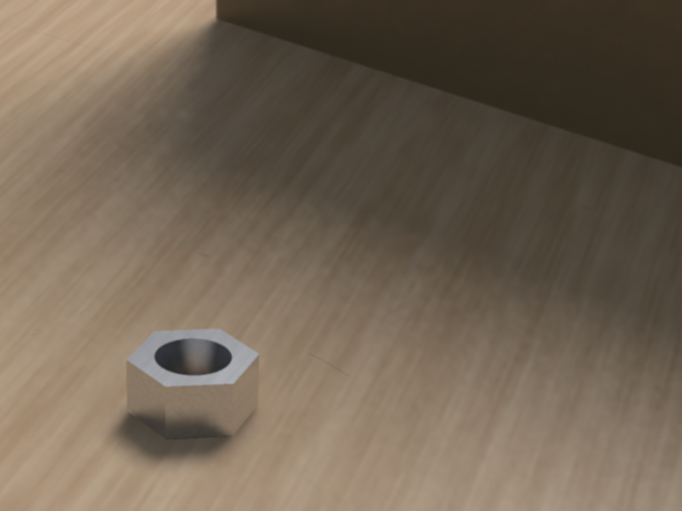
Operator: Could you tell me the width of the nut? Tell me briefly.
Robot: The physical width of the nut comes out to 2.2 cm.
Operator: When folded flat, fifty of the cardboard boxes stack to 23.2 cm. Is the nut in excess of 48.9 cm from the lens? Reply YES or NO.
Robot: NO
